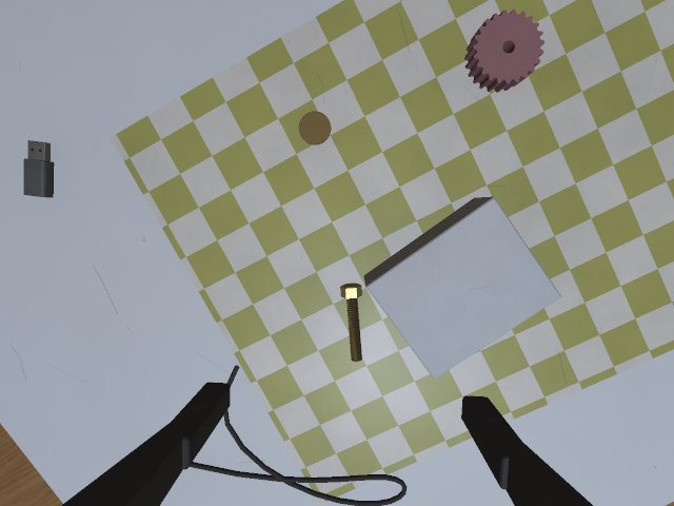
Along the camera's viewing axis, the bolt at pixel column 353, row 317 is 9.5 inches out.
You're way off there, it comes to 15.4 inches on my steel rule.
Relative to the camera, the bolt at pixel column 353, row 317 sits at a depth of 15.4 inches.
